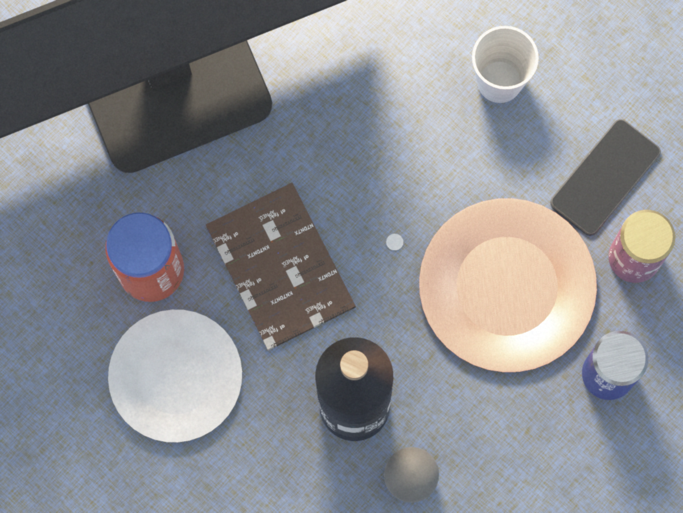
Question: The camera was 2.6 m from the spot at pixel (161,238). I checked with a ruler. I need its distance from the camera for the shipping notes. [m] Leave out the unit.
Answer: 2.6

